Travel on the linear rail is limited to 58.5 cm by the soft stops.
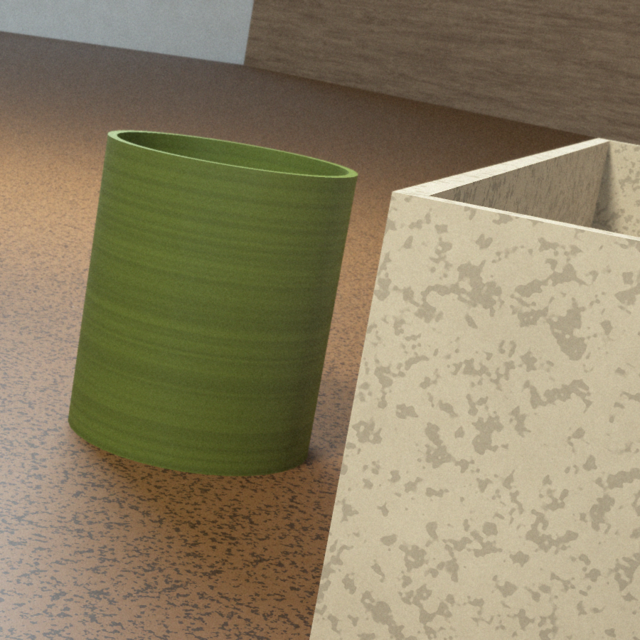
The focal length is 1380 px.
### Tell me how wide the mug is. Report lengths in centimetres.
8.3 cm

